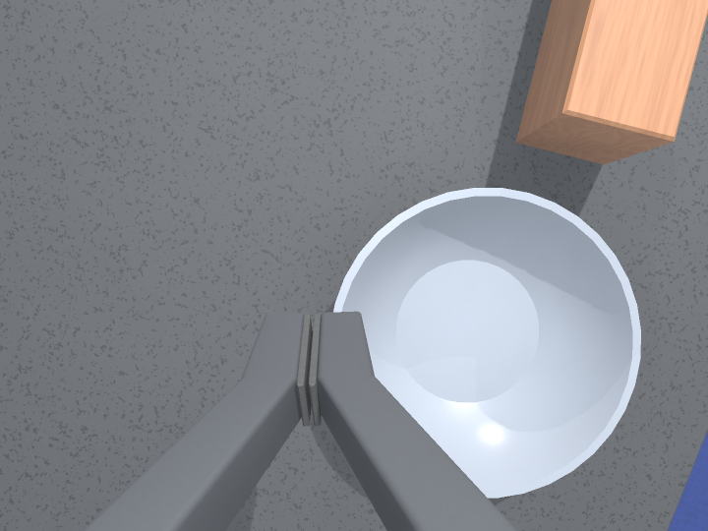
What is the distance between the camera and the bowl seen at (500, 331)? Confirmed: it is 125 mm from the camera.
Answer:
125 mm
